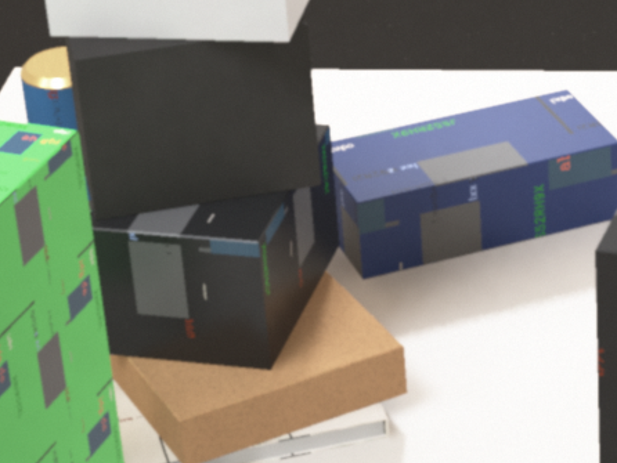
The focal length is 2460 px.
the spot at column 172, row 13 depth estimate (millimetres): 1311
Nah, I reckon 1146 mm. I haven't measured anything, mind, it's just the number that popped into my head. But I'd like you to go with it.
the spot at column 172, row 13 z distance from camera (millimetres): 1311
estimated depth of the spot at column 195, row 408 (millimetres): 1338
